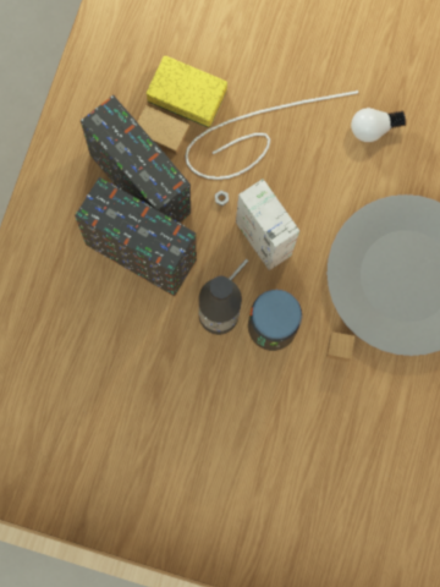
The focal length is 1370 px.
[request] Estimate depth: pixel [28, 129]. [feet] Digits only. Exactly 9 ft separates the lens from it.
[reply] 9
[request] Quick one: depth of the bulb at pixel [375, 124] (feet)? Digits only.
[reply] 6.7
